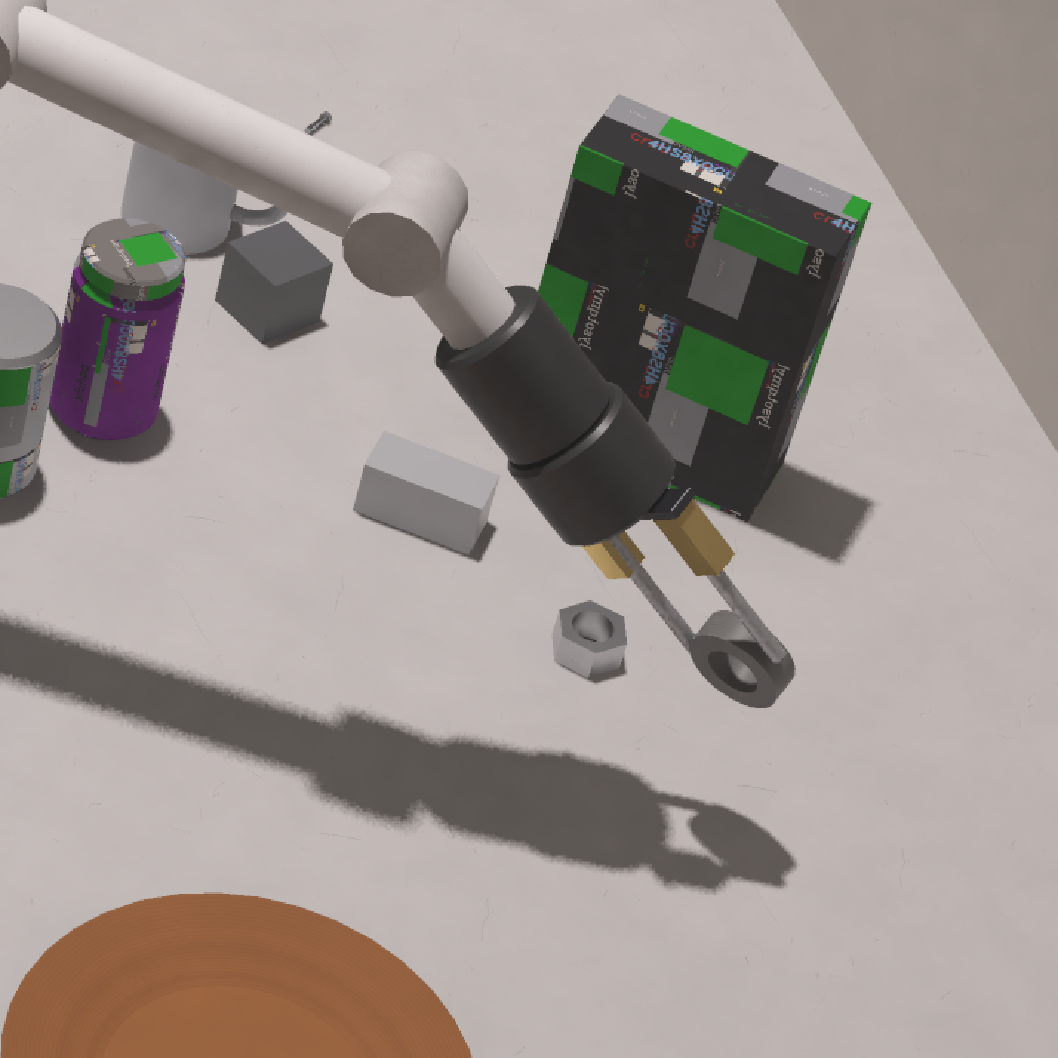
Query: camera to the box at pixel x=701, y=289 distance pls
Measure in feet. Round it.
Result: 9
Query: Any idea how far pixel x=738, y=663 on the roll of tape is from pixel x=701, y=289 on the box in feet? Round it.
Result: 1
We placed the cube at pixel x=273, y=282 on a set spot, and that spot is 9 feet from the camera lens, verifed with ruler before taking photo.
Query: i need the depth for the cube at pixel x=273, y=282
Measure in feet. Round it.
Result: 9
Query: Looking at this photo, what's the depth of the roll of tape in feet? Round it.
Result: 8
